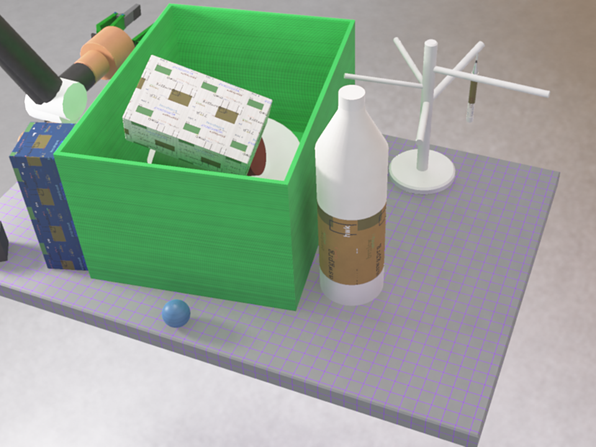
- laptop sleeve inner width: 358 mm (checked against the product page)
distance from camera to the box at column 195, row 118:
1029 mm.
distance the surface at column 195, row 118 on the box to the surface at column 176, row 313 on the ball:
254 mm.
